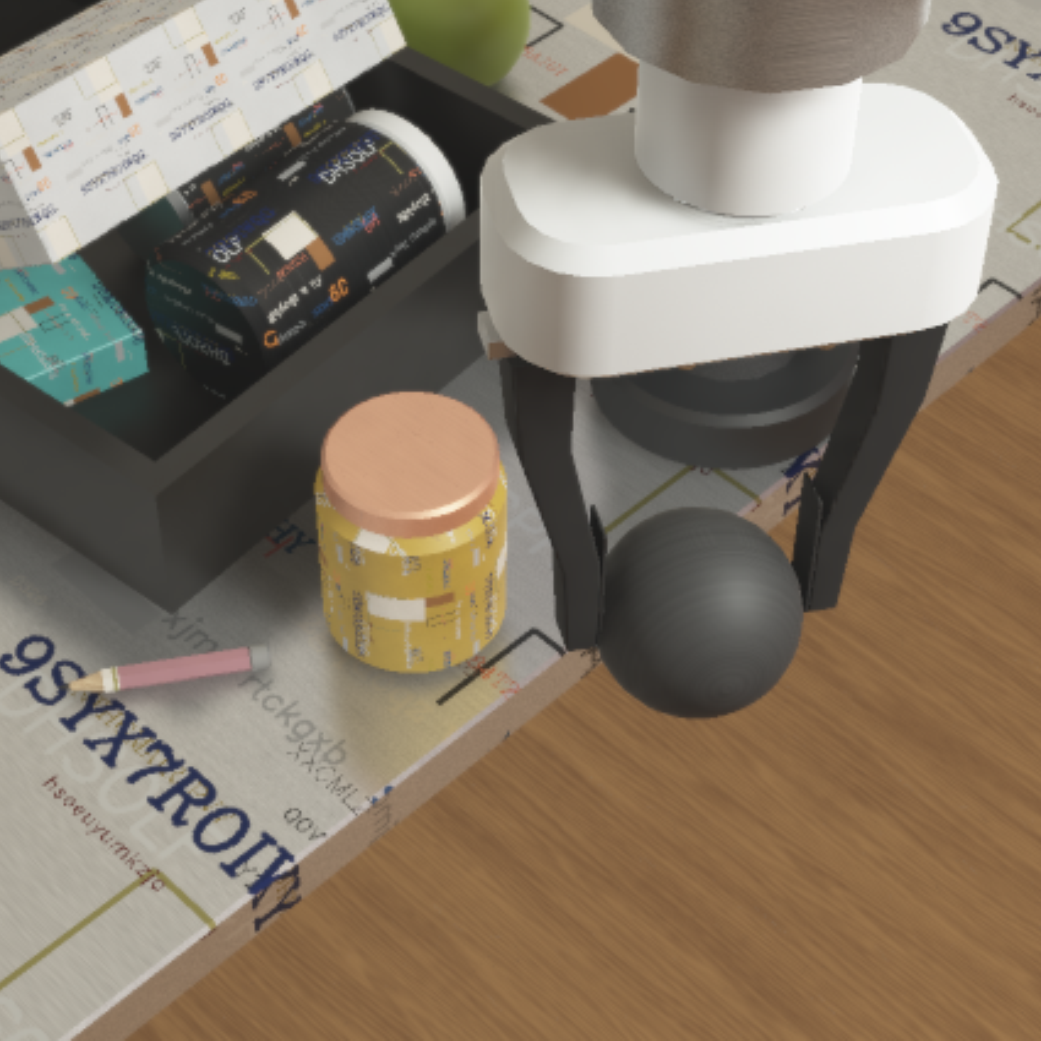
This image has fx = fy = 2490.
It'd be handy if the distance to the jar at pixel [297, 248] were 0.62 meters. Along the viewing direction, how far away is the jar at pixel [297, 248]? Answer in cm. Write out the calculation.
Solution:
Actual size ≈ 15.7 cm
Edge pixels: (168, 345), (430, 140)
Apparent size = √((430 - 168)² + (345 - 140)²) = 333 px
Distance from the camera = focal length · actual size / apparent size = 2490 · 15.7 / 333 = 117.4 cm
